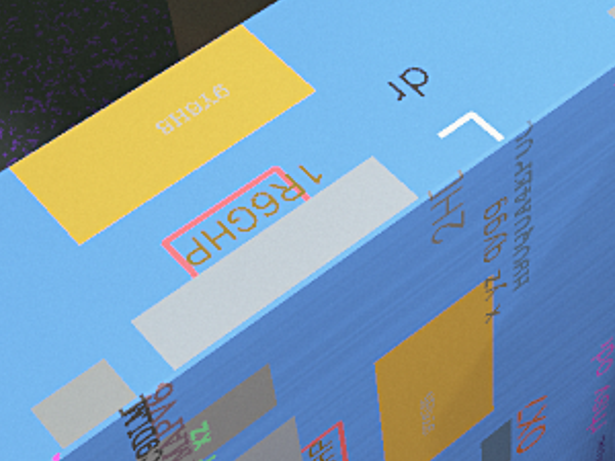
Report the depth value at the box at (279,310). The camera sees the box at (279,310) at a depth of 11.5 in.
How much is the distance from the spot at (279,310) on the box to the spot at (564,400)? Taking depth into account, the spot at (279,310) on the box and the spot at (564,400) are 5.4 in apart.
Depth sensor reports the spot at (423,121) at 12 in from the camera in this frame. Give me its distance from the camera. The spot at (423,121) sits 12 in from the camera.
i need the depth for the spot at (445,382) The distance between the lens and the spot at (445,382) is 13.7 in.
